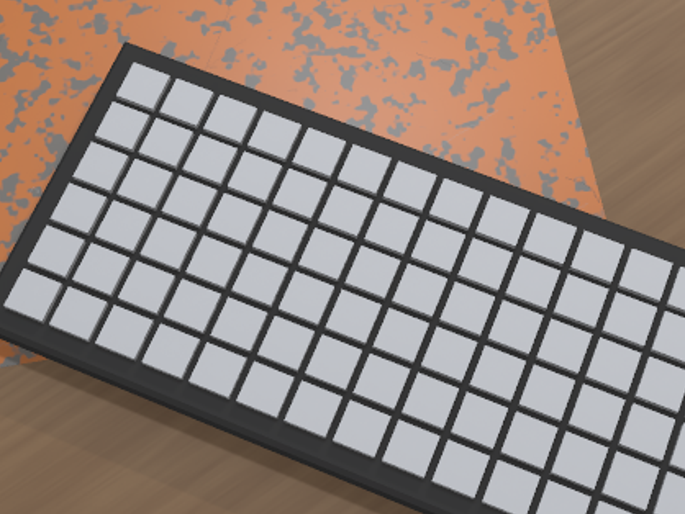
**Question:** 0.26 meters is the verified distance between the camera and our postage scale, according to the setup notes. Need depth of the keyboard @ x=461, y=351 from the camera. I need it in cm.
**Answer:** 47.5 cm.

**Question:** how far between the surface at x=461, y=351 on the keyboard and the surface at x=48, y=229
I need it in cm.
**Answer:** 16.3 cm.

